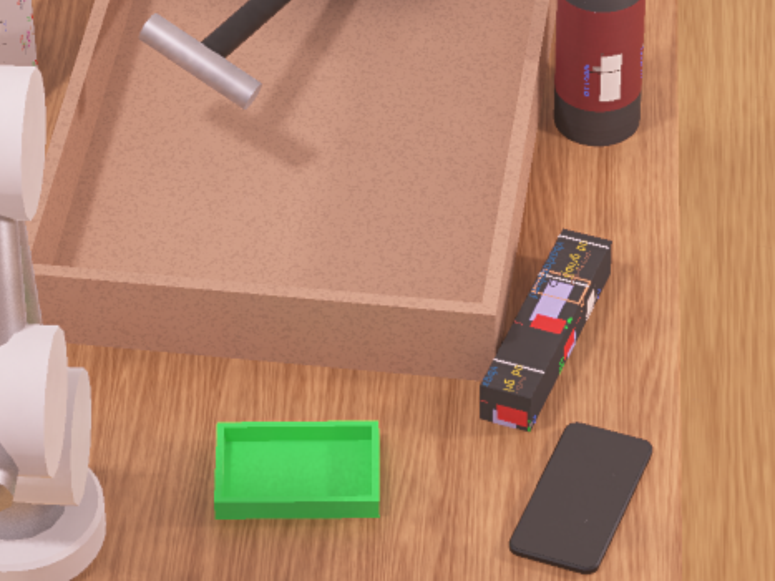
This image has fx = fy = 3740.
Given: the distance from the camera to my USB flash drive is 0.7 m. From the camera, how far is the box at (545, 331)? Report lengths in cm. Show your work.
True size ~ 5.1 cm
Endpoints: (518, 316), (573, 343)
Size in the image = sqrt((573 - 518)**2 + (343 - 316)**2) = 61 px
Depth = focal length * true size / size in the image = 3740 * 5.1 / 61 = 312.7 cm
